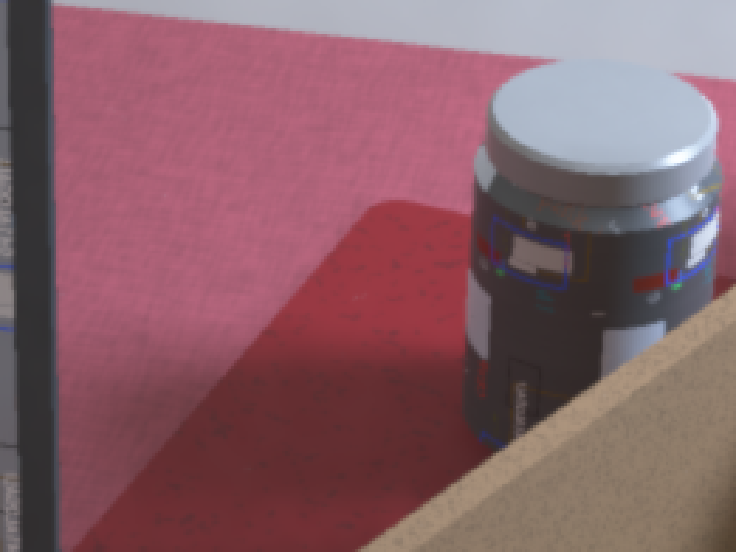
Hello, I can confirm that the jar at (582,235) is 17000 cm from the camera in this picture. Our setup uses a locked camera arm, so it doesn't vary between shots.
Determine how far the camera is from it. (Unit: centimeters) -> I think there's been a mix-up: it looks like 115.8 cm, not 17000 cm.
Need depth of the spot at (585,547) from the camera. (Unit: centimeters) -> 95.2 cm
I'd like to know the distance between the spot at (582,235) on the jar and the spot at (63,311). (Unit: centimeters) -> 21.1 cm
